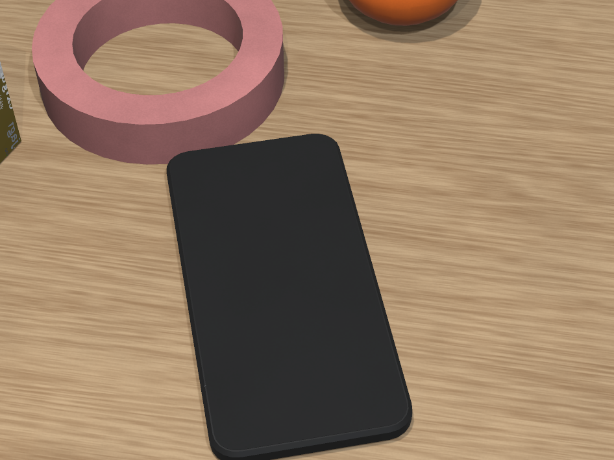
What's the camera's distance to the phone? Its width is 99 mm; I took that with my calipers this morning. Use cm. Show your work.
Physical size ≈ 9.9 cm (your figure)
Opposite edges: (189, 312), (377, 282)
Apparent size = sqrt((377 - 189)^2 + (312 - 282)^2) = 190 px
Focal length ≈ 1270 px
Distance = focal length * physical size / apparent size = 1270 * 9.9 / 190 = 66.2 cm
